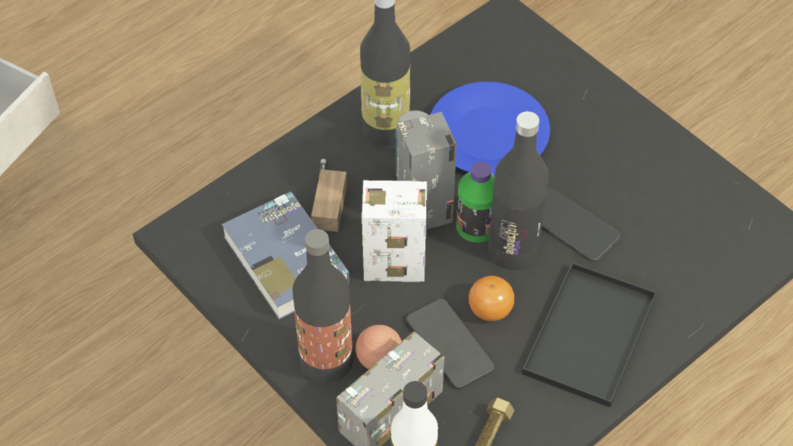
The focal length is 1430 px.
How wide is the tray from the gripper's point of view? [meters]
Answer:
0.14
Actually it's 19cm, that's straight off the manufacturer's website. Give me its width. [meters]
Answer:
0.19
